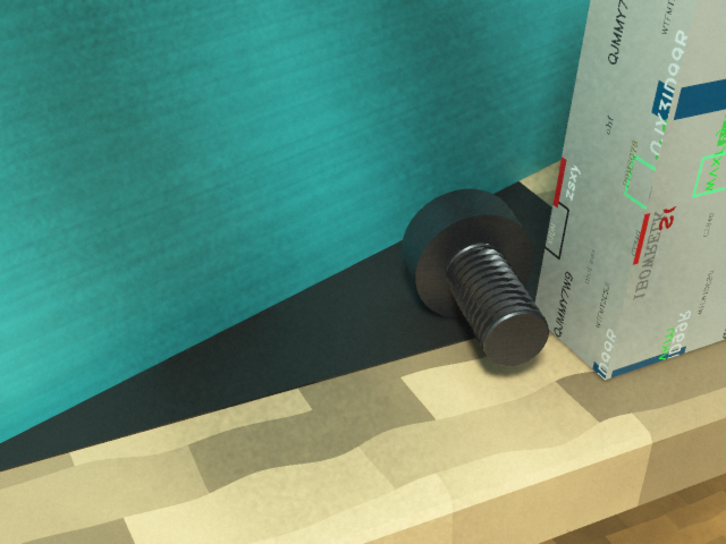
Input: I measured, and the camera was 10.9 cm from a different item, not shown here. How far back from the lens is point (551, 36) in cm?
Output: 38.7 cm
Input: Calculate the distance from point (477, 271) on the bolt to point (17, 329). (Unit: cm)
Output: 12.8 cm
